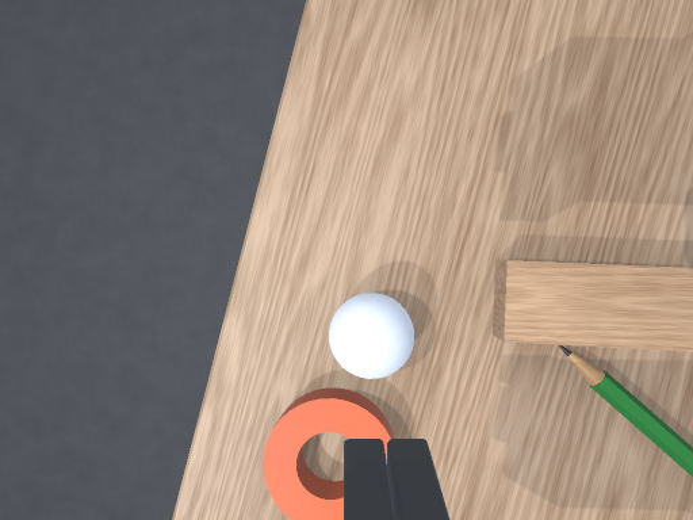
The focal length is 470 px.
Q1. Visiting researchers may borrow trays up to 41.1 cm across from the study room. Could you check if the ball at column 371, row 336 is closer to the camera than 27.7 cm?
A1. Yes

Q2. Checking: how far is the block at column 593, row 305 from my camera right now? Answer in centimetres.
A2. 21.2 cm

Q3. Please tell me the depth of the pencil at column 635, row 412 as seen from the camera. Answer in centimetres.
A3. 22.2 cm

